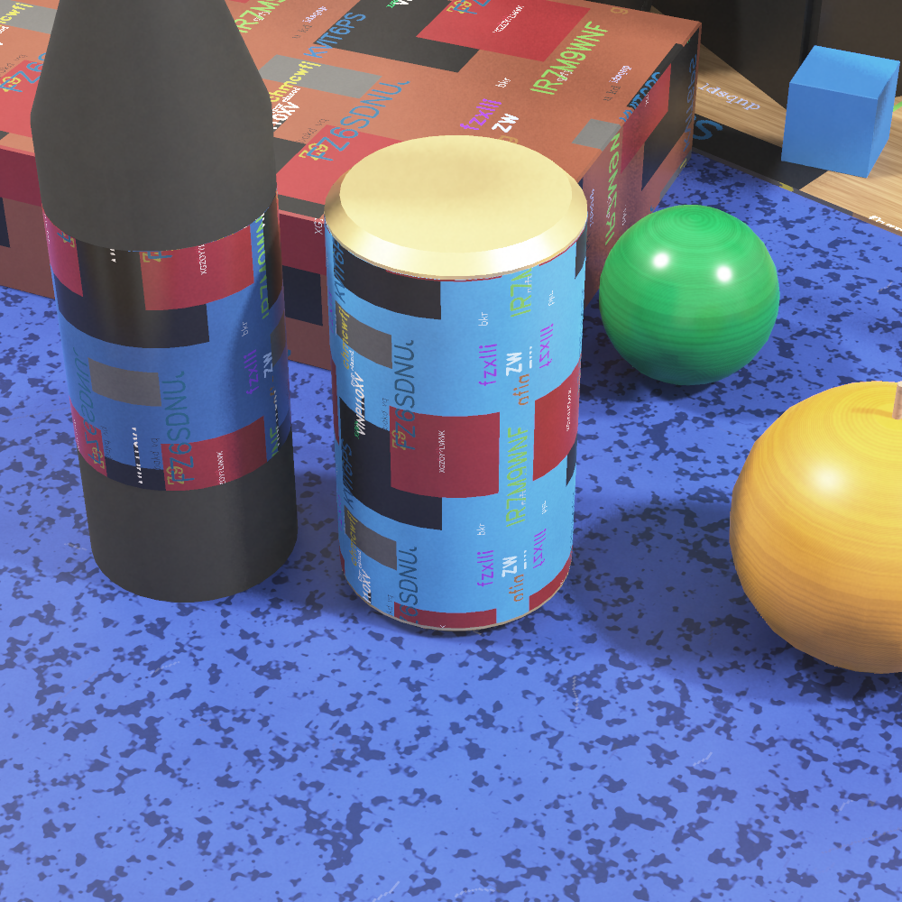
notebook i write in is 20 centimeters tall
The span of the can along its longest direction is 13.3 centimeters.
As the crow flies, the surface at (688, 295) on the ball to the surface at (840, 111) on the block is 16.5 centimeters.
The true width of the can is 6.4 centimeters.
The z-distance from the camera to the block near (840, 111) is 73.6 centimeters.
